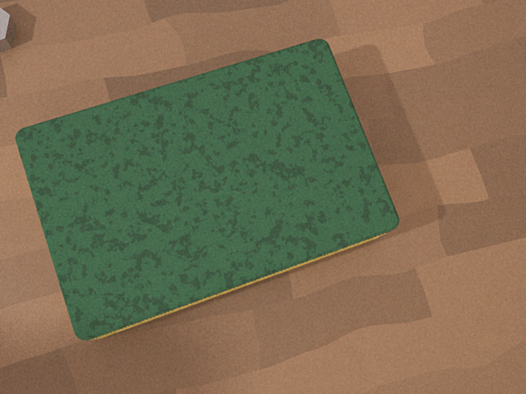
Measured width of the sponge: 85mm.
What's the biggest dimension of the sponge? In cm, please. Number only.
12.9
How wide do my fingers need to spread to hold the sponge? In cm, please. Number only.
8.5
